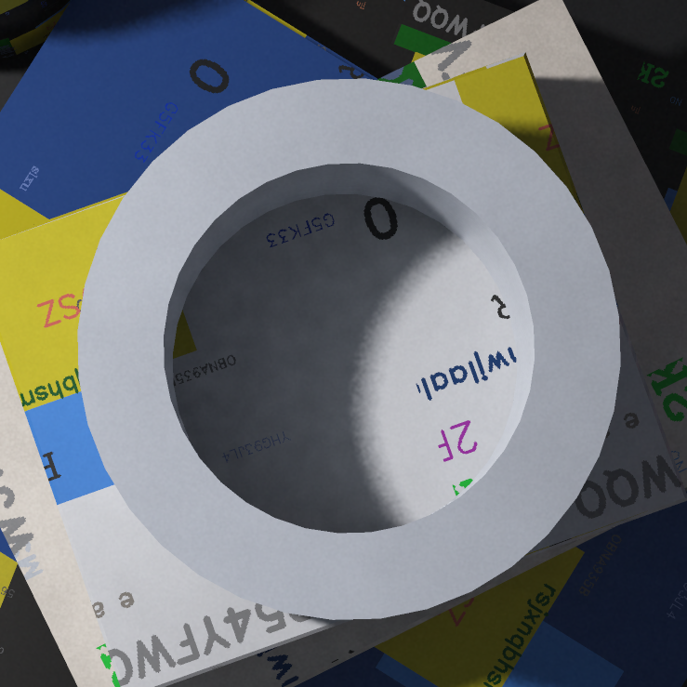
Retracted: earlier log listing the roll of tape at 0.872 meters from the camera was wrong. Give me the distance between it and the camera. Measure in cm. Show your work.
Real span ≈ 11.1 cm
Edge pixels: (78, 349), (619, 349)
Span in pixels = 619 − 78 = 541 px
Focal length ≈ 3000 px
Depth = focal length × real span ÷ span in pixels = 3000 × 11.1 ÷ 541 = 61.6 cm
